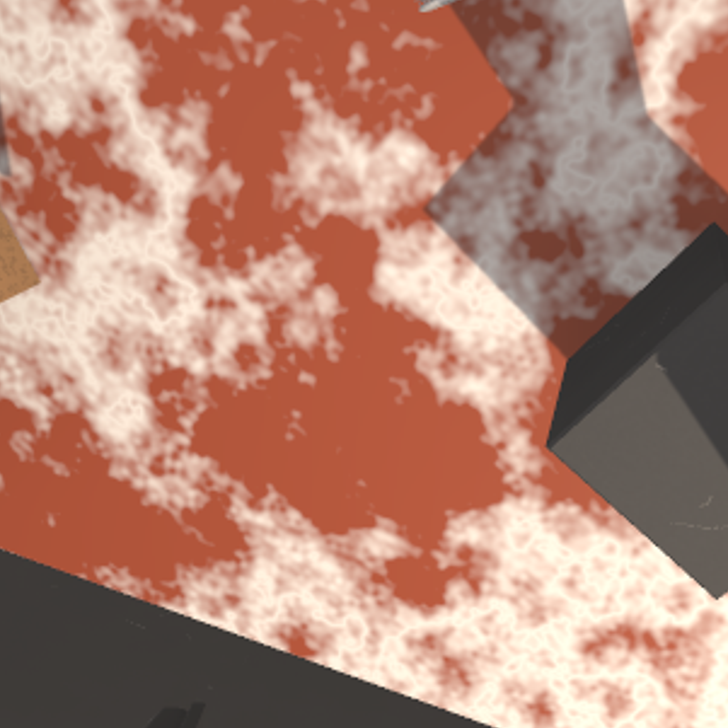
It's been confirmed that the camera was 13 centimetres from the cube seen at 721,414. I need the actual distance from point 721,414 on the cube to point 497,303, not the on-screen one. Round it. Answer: 5 centimetres.
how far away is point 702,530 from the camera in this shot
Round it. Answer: 14 centimetres.
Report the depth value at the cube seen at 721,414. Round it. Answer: 13 centimetres.
